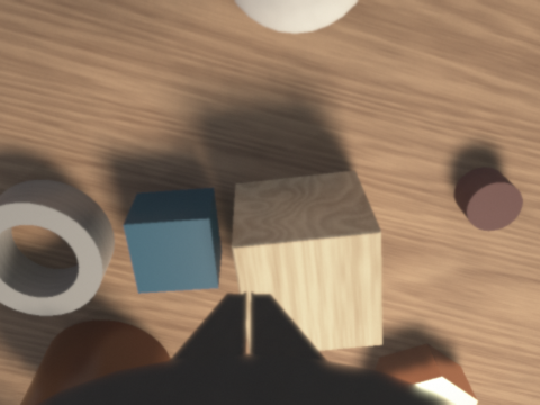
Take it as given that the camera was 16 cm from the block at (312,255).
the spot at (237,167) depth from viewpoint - 19 cm.
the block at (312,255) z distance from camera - 16 cm.
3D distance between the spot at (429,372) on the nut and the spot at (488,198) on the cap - 8 cm.
